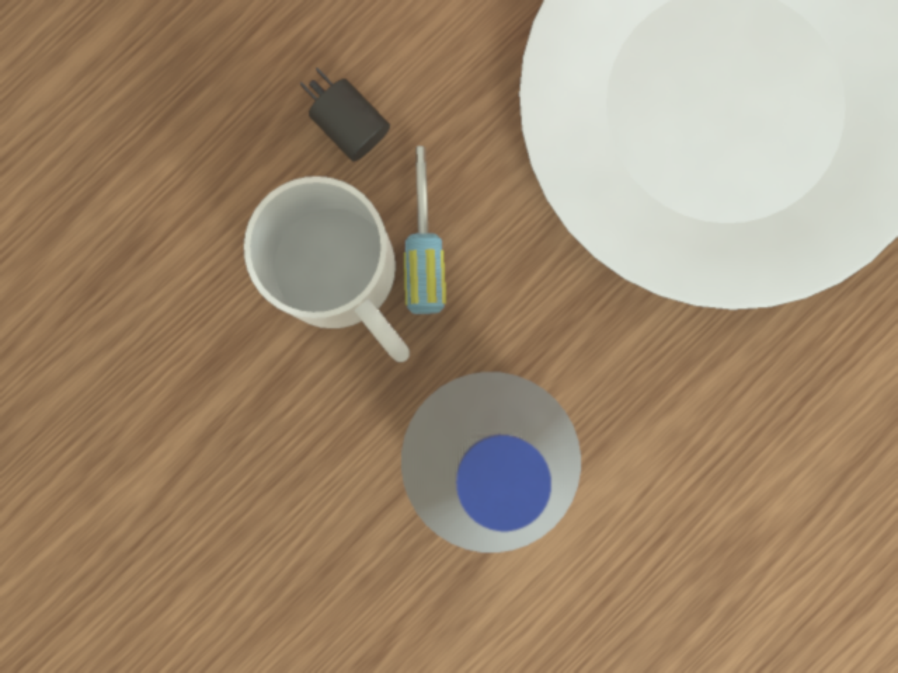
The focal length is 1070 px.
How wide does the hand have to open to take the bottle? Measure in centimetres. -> That'd be about 7.4 centimeters.
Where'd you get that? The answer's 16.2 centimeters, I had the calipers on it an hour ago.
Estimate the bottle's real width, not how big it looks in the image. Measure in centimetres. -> 16.2 centimeters
